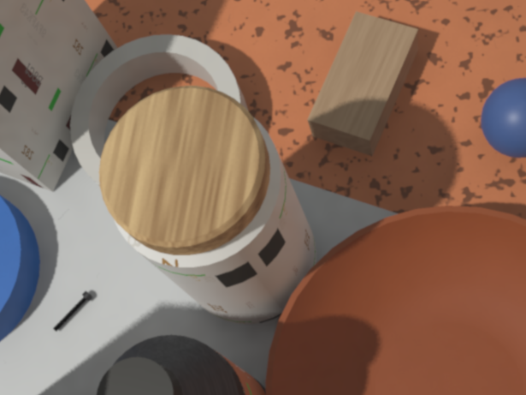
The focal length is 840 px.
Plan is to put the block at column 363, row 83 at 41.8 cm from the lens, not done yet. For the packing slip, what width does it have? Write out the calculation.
Distance from the camera ≈ 44.8 cm
Edges: (330, 67), (397, 96)
Size in pixels = √((397 − 330)² + (96 − 67)²) = 73 px
Physical size = distance from the camera × size in pixels ÷ focal length = 44.8 × 73 ÷ 840 = 3.9 cm
